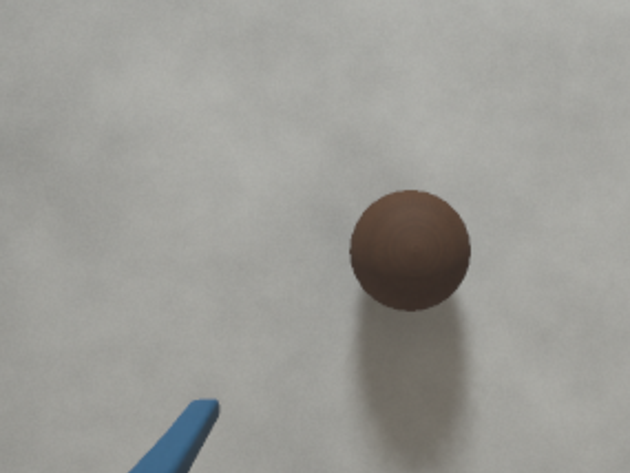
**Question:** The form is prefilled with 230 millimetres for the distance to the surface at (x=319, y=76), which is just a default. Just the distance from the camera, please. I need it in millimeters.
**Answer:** around 270 mm

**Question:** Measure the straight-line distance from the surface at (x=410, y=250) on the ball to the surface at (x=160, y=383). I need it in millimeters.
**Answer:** around 99 mm

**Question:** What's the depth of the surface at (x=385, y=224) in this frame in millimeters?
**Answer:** around 231 mm

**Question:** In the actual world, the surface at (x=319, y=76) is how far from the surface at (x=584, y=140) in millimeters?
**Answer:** around 100 mm

